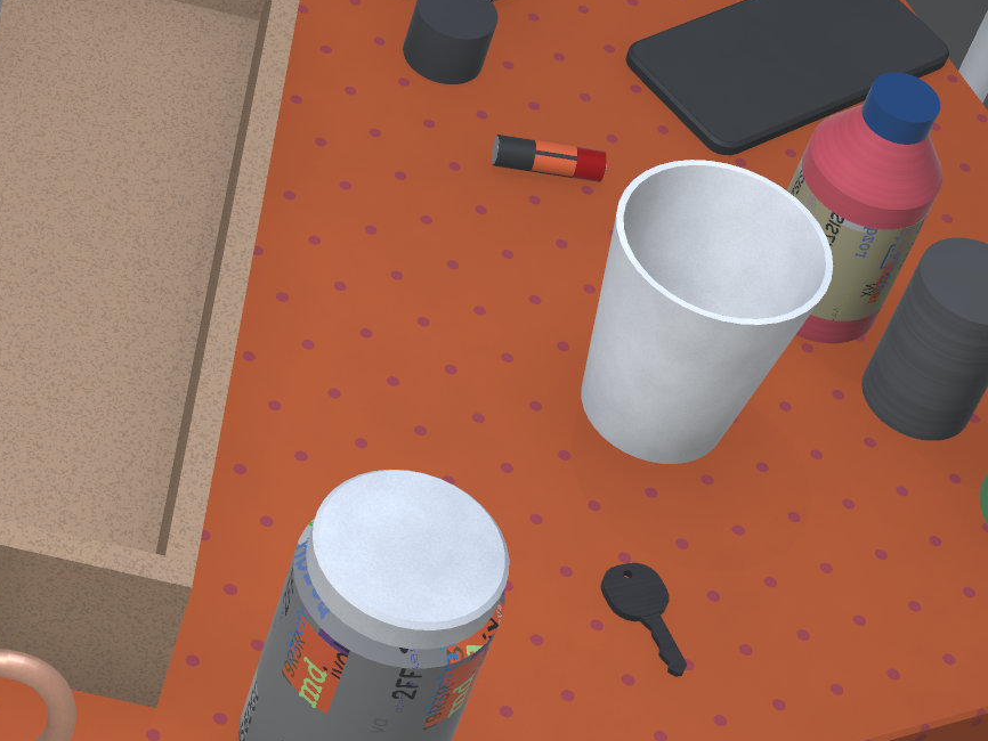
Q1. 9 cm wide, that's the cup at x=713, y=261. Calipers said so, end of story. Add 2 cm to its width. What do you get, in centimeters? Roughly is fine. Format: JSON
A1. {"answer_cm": 11}

